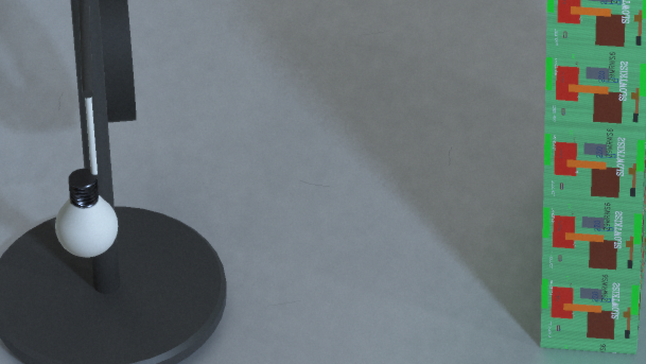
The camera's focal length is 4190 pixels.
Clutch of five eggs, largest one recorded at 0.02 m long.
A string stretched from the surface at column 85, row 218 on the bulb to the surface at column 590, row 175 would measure 0.31 m.
